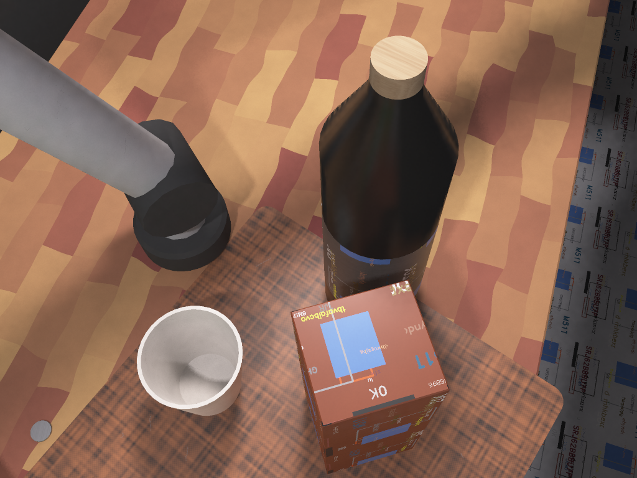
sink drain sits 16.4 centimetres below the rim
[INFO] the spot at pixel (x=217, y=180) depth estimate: 67.5 centimetres
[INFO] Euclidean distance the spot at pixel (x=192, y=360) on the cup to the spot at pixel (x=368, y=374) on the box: 25.9 centimetres
